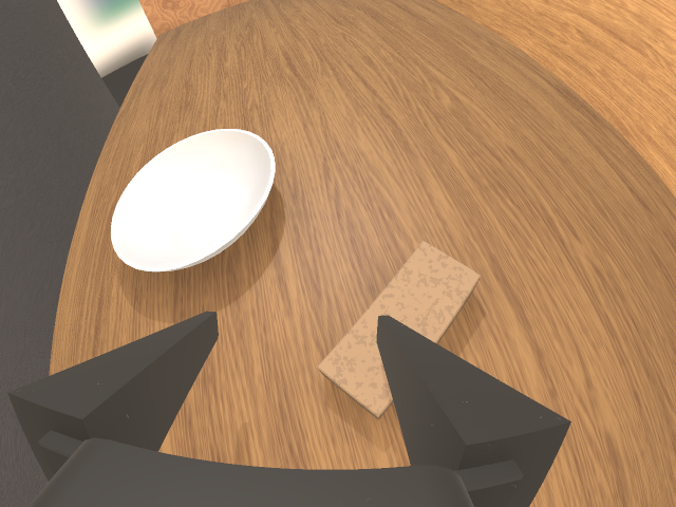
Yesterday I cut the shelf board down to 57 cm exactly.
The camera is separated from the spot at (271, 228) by 24 cm.
